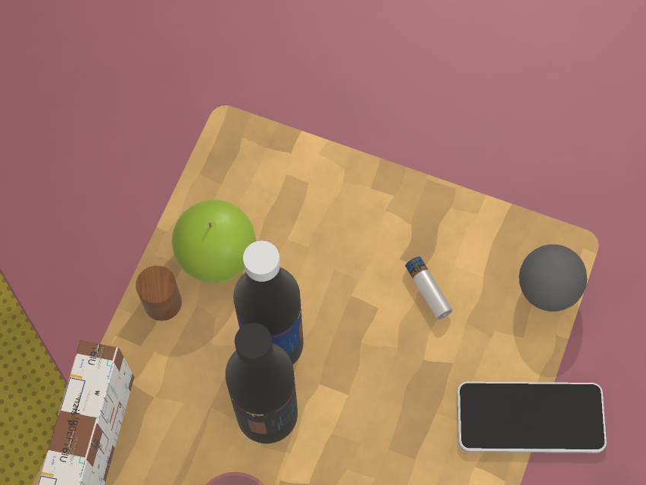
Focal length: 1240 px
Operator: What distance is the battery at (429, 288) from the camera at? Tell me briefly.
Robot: Around 124.2 cm.
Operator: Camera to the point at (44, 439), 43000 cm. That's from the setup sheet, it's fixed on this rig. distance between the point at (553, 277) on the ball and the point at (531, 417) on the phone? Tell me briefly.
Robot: approx 13.7 cm
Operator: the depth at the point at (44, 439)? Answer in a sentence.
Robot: I think there's been a mix-up: it looks like 213.6 cm, not 43000 cm.
